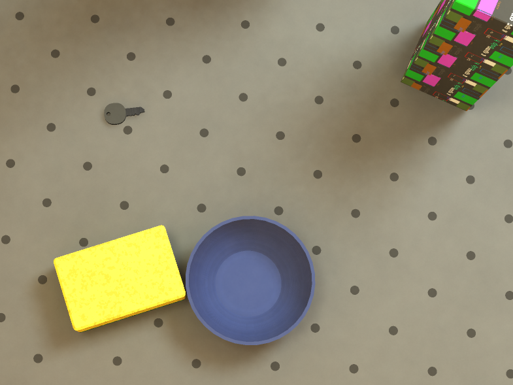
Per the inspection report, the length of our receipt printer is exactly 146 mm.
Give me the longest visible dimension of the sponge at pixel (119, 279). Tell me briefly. Estimated 105 mm.
